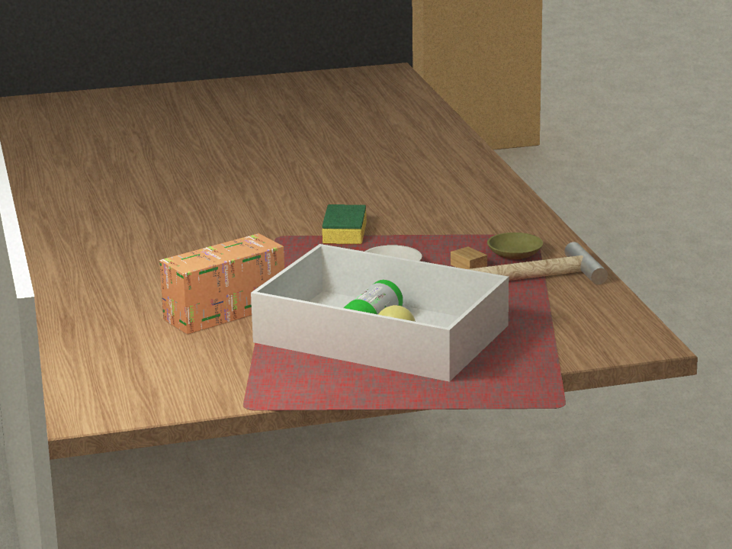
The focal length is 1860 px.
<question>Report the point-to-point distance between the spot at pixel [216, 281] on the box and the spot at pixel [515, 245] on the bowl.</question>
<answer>0.52 meters</answer>
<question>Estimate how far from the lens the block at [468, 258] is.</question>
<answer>2.81 meters</answer>
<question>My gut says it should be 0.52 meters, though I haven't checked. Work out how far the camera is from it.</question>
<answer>2.81 meters</answer>
